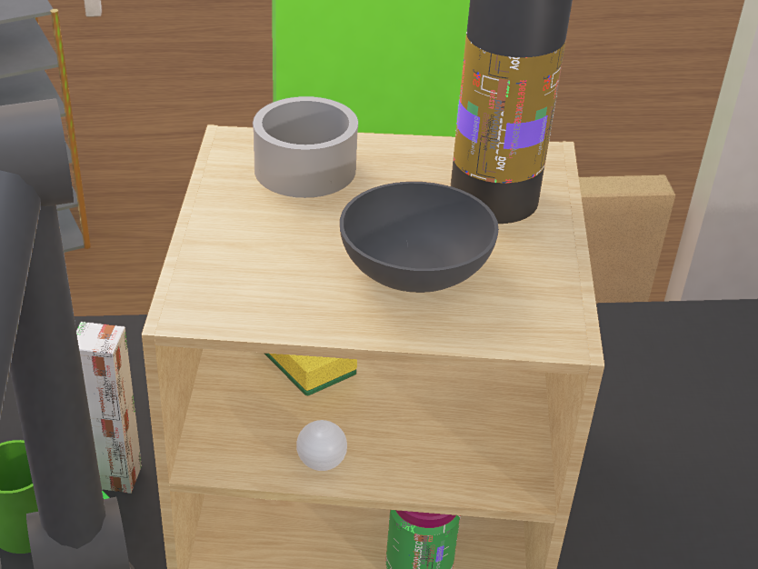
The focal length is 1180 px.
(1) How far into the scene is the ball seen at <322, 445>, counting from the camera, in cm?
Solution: around 97 cm
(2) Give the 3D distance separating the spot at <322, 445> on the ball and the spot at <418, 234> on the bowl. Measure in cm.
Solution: around 19 cm
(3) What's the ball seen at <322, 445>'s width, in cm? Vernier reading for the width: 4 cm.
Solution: 4 cm
